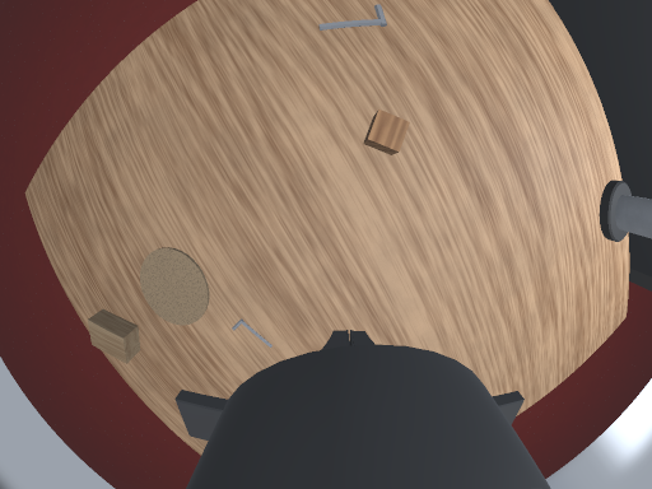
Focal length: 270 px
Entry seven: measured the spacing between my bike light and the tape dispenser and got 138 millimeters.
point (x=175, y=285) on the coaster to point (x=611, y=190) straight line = 566 millimeters
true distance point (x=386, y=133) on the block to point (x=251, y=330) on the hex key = 229 millimeters
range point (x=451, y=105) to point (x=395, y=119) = 76 millimeters
